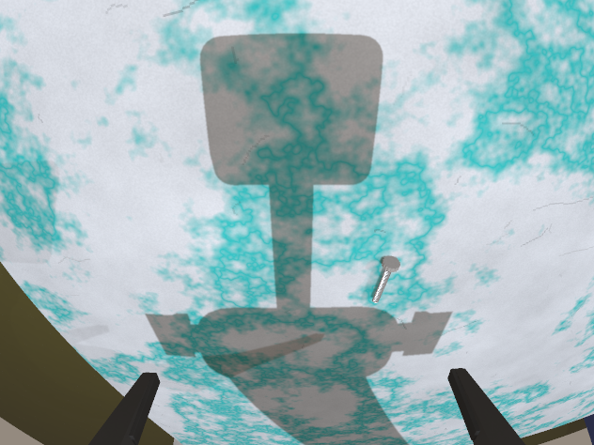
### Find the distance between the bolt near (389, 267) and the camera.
about 137 mm

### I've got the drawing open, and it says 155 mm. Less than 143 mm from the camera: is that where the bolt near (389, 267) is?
no

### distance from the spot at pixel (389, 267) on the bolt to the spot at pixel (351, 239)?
about 21 mm

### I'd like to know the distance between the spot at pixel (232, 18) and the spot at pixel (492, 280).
about 169 mm

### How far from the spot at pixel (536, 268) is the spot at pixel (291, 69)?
about 160 mm

